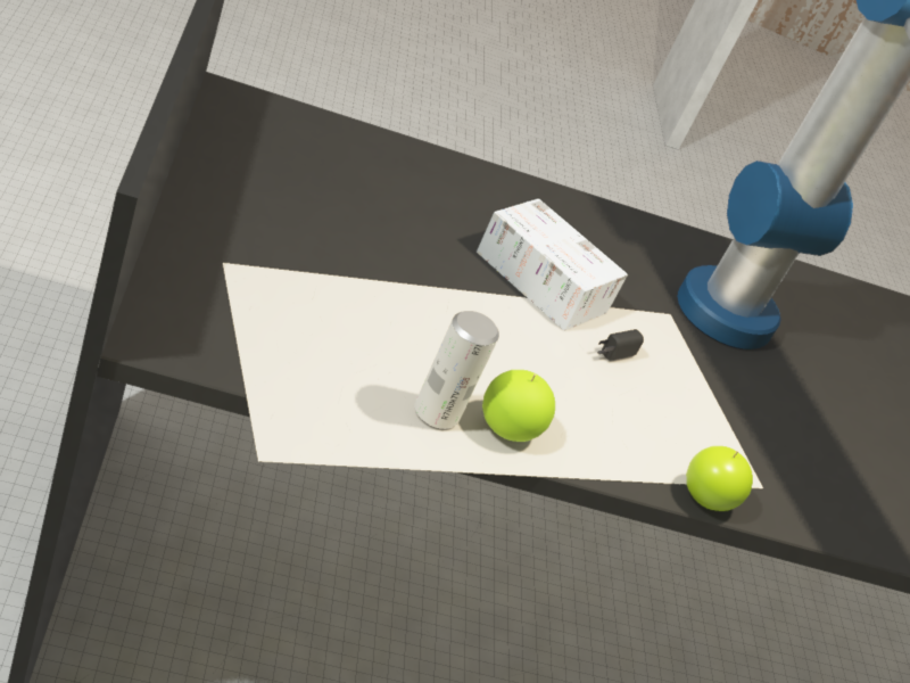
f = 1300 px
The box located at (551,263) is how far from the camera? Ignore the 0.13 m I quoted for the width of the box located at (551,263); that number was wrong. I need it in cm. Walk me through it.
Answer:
True span ~ 11.1 cm
Opposite edges: (523, 294), (576, 232)
Span in pixels = sqrt((576 - 523)**2 + (294 - 232)**2) = 82 px
Depth = focal length * true span / span in pixels = 1300 * 11.1 / 82 = 176.0 cm
